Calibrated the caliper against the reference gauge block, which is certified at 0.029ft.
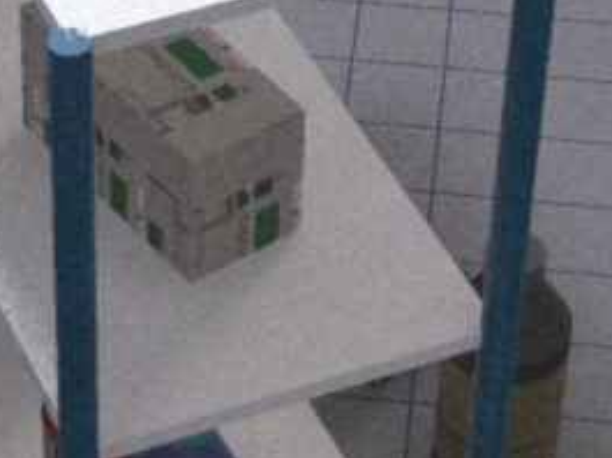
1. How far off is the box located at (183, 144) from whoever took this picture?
4.2ft
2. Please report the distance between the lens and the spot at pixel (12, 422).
5.2ft
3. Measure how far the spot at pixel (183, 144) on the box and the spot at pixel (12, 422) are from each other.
1.1ft
